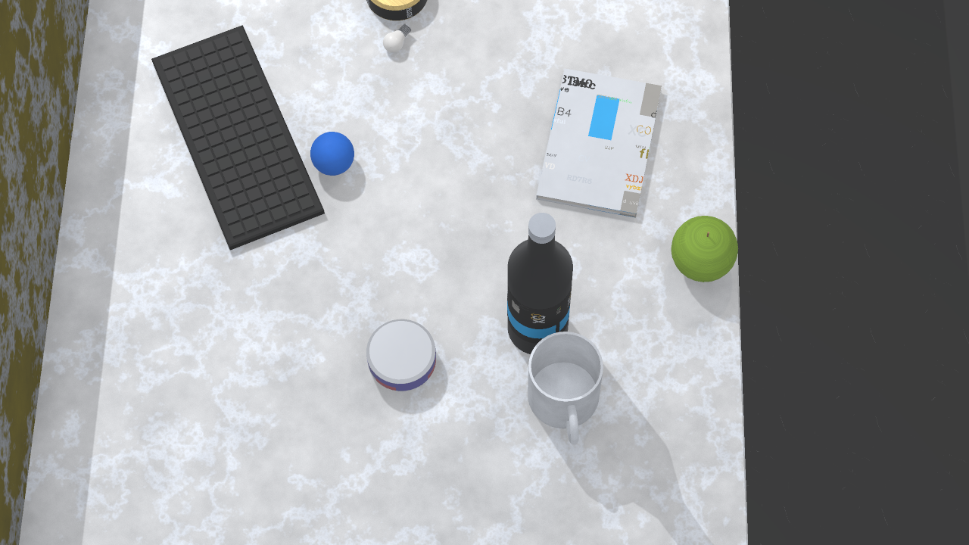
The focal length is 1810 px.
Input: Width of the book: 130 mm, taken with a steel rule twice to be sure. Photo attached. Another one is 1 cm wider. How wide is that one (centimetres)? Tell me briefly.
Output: It works out to 14 cm.
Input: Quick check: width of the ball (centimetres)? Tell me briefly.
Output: The width of the ball is 6 cm.
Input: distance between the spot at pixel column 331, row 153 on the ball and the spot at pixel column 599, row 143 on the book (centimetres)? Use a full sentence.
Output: Measured point to point, the spot at pixel column 331, row 153 on the ball and the spot at pixel column 599, row 143 on the book are 35 cm apart.
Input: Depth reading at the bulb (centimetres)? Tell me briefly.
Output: The scene depth at the bulb is 243 cm.
